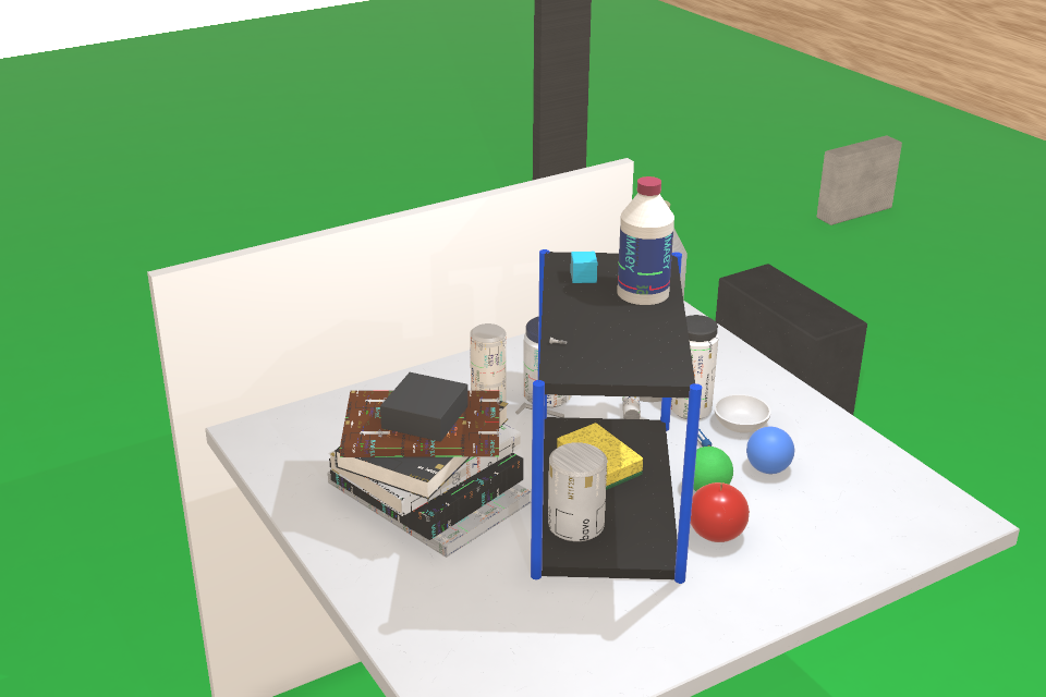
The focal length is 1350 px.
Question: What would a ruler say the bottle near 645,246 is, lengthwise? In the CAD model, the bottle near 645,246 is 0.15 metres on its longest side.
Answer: 0.15 metres

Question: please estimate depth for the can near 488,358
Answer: 1.8 metres

